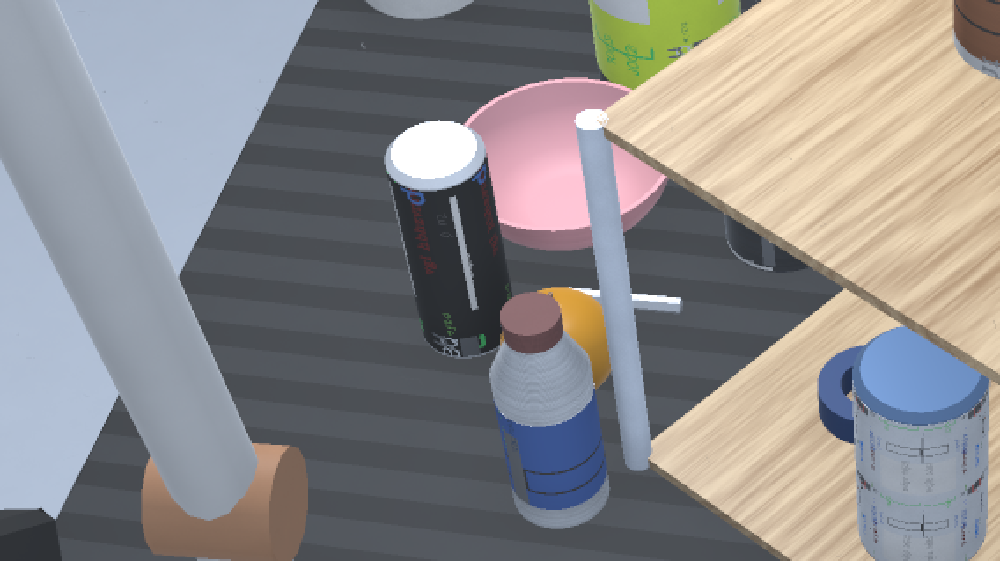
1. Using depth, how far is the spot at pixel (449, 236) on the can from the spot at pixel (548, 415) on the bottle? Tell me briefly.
That's roughly 0.14 m.
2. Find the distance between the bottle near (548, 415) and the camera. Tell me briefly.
Around 1.25 m.
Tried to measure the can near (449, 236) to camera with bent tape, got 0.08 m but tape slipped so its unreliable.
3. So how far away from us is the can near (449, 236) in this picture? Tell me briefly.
It's roughly 1.33 m from the lens.
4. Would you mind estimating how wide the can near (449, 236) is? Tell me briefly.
Probably around 0.05 m.
